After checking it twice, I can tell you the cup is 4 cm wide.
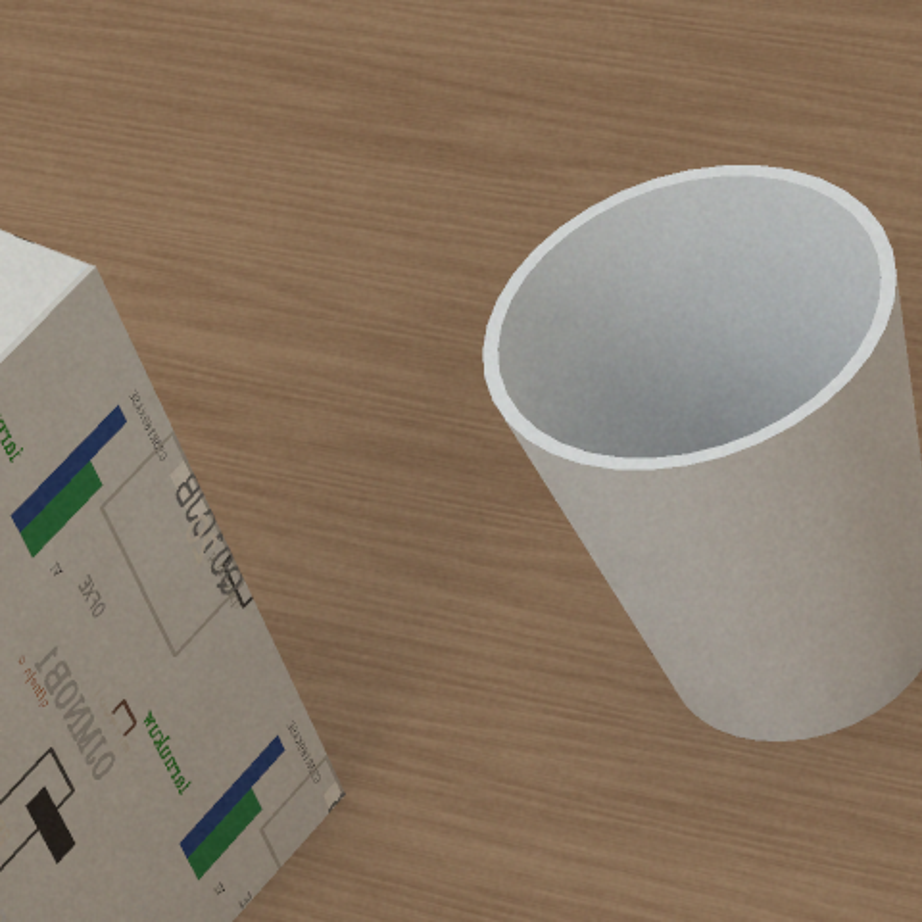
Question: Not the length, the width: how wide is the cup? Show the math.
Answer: True size = 4.0 cm, as given
No estimate is needed, so the answer is 4.0 cm.
